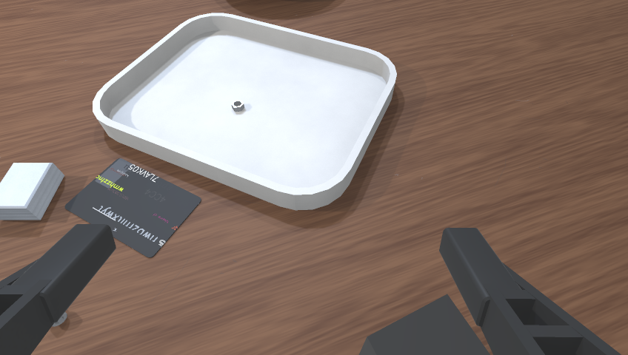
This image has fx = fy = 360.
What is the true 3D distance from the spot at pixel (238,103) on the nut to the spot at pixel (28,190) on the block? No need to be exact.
roughly 17 centimetres

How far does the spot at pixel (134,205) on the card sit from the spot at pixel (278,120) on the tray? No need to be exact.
About 13 centimetres.

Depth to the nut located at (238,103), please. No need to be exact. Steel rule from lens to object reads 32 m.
It looks closer to 32 centimetres, so I'd double-check that 32 m.

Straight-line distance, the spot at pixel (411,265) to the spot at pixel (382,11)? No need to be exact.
approx 32 centimetres

